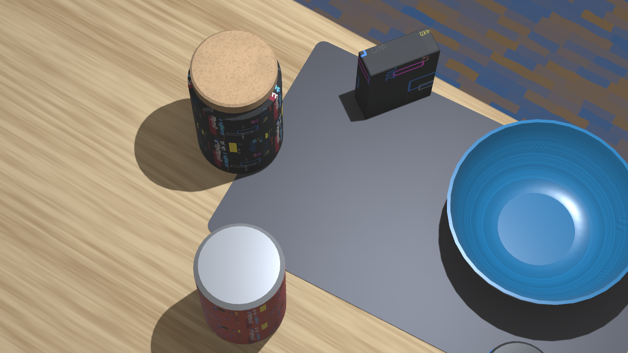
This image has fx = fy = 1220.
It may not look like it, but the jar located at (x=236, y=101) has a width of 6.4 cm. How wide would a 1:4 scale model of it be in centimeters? It works out to 1.6 cm.
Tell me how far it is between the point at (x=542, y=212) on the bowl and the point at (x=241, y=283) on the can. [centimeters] I get 25.6 cm.
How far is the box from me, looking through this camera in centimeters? 90.8 cm from the camera.
